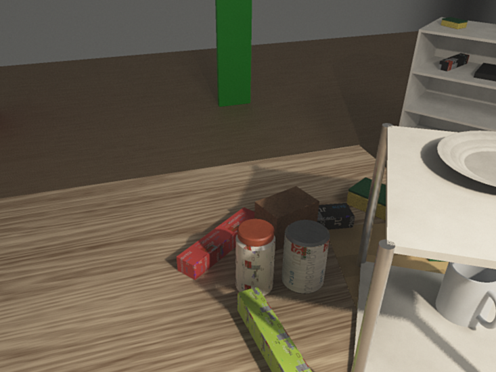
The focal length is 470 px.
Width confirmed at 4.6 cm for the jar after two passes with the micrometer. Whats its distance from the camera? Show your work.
True span: about 4.6 cm (from the question)
Edge pixels: (235, 257), (274, 257)
Span in the image = 274 - 235 = 39 px
Distance = focal length * true span / span in the image = 470 * 4.6 / 39 = 55.4 cm
